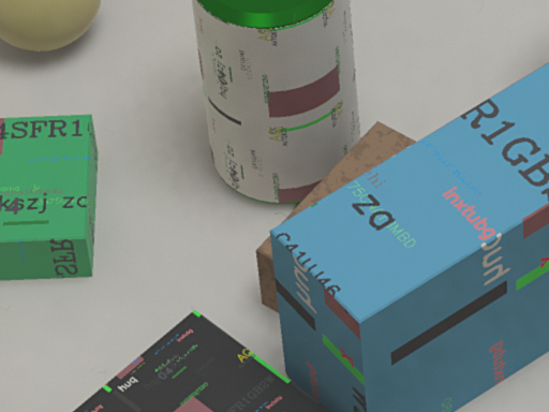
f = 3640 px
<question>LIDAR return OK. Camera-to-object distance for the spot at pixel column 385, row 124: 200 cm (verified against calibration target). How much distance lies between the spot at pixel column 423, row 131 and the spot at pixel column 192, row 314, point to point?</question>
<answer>19 cm</answer>
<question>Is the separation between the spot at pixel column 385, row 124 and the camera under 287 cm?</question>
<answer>yes</answer>
